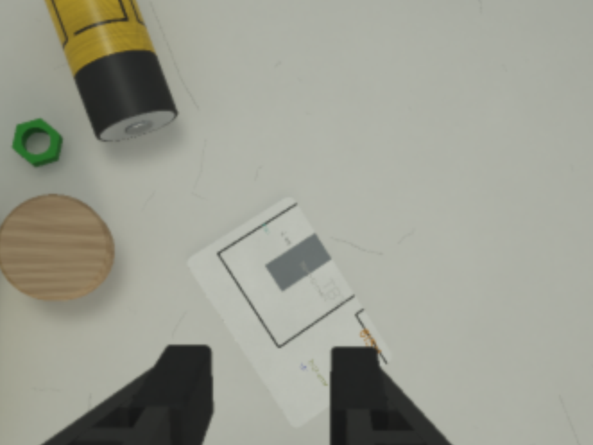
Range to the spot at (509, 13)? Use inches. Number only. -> 12
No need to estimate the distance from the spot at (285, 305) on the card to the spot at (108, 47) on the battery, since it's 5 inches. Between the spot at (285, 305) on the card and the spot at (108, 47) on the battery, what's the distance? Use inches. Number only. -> 5
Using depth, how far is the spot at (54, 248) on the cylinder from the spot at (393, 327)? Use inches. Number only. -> 6
